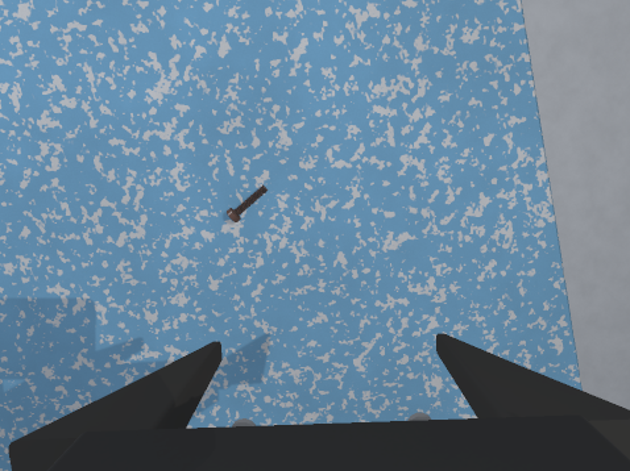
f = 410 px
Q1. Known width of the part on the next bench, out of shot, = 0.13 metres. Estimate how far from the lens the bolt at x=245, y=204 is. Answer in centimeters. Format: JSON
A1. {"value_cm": 25.3}

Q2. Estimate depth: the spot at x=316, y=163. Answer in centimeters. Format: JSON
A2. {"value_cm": 25.6}

